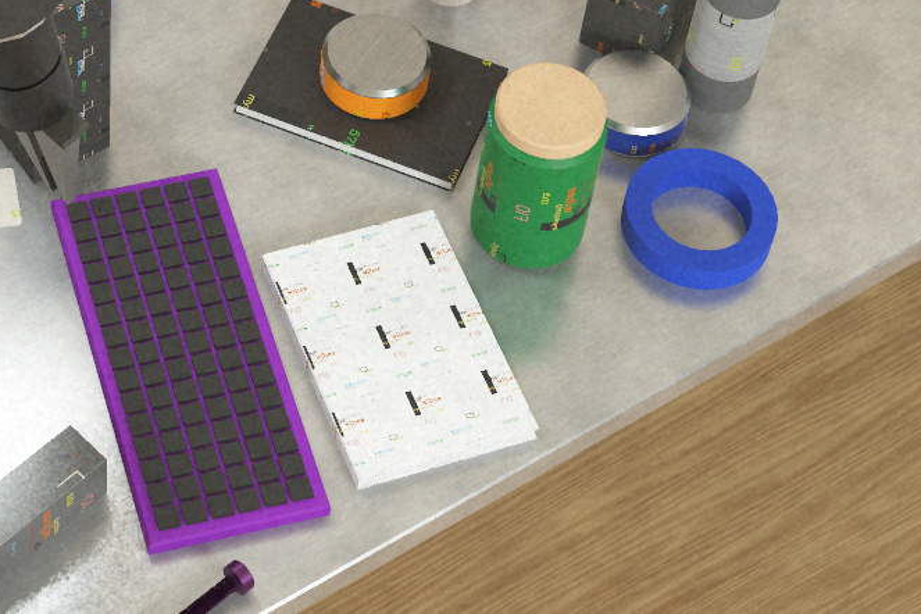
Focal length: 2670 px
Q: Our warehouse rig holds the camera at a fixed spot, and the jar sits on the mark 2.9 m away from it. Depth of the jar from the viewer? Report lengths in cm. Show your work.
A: Distance from the camera = 290.0 cm (from the question)
So the depth is 290.0 cm.
